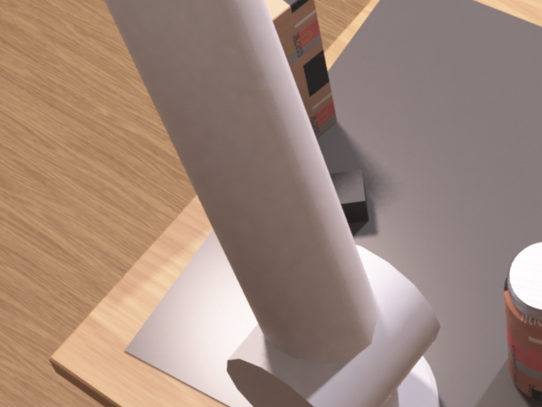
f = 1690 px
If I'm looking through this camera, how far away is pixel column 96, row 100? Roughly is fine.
249 centimetres
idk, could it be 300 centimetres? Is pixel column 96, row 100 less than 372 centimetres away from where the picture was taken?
Yes
